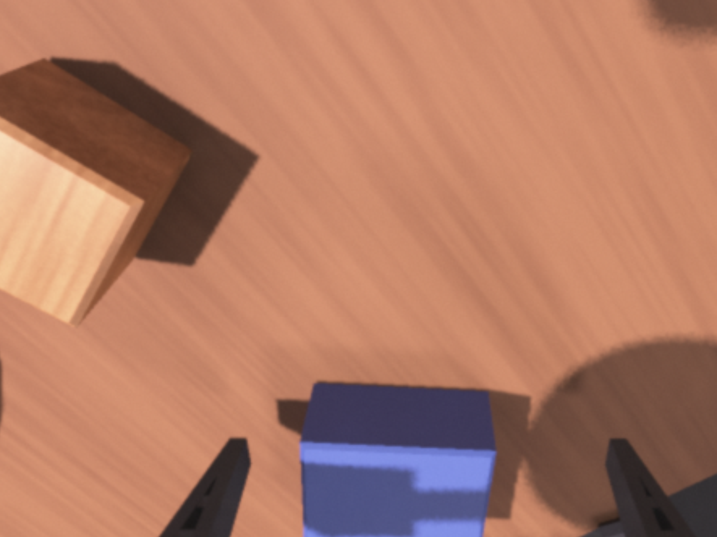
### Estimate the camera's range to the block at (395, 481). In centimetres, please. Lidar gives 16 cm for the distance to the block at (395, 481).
16 centimetres.

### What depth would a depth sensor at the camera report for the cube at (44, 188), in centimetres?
12.5 centimetres.

